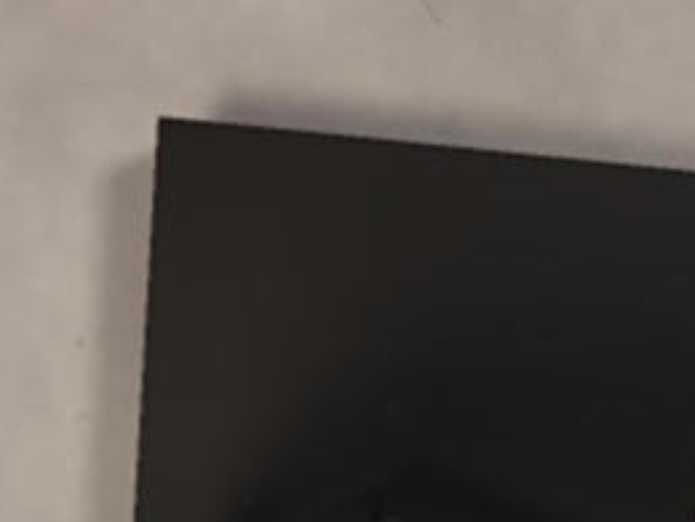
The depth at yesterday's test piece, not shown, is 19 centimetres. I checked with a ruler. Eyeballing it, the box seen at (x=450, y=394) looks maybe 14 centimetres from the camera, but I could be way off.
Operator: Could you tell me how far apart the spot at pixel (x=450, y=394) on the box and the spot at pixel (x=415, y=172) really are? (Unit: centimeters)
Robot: 5
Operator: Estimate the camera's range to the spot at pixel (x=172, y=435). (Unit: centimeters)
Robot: 18
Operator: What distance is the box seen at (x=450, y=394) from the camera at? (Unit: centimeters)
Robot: 18
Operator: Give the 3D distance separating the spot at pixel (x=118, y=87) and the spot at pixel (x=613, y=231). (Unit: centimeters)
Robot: 14
